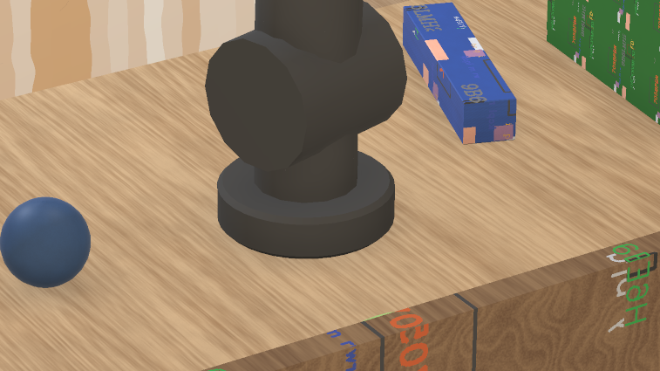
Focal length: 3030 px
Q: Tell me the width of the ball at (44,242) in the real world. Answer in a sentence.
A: The ball at (44,242) measures 0.07 m across.
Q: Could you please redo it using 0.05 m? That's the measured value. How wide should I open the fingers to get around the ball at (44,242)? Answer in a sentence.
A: The ball at (44,242) measures 0.05 m across.
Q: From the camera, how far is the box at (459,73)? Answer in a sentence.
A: The box at (459,73) is at a depth of 1.92 m.
